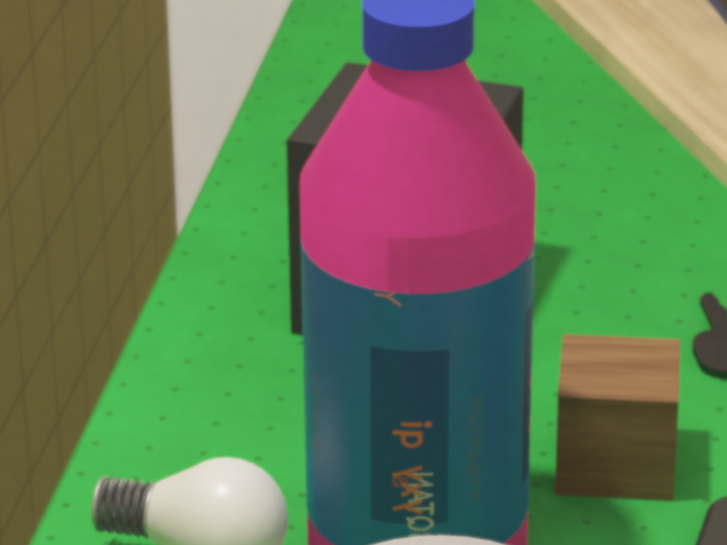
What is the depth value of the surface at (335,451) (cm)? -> Its depth is about 83.9cm.
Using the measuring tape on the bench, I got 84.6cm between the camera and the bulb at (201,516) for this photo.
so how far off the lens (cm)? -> That's 84.6cm.
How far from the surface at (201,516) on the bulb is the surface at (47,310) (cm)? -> It comes to 42.3cm.
